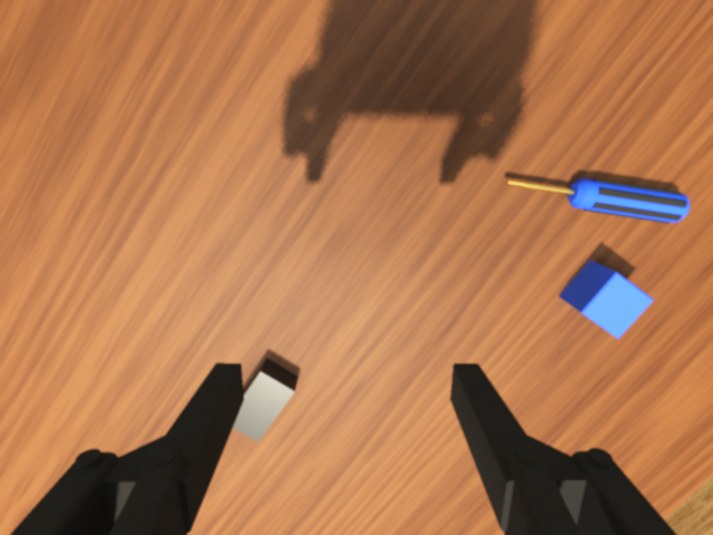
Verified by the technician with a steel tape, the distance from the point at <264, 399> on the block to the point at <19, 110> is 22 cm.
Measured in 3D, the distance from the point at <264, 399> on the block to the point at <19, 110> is 22 cm.
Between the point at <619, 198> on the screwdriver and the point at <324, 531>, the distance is 31 cm.
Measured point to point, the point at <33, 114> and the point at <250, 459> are 26 cm apart.
